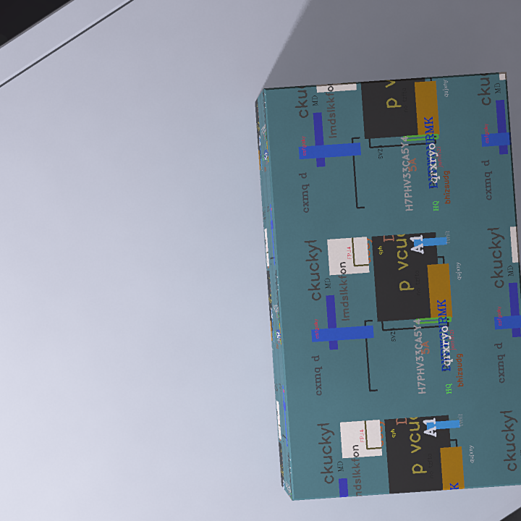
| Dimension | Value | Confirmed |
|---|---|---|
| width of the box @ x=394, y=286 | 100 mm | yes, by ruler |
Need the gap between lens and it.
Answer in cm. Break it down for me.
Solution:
True span ≈ 10.0 cm (your figure)
Edges: (269, 295), (520, 277)
Span in the image = √((520 - 269)² + (295 - 277)²) = 252 px
Focal length ≈ 2100 px
Depth = focal length × true span / span in the image = 2100 × 10.0 / 252 = 83.3 cm
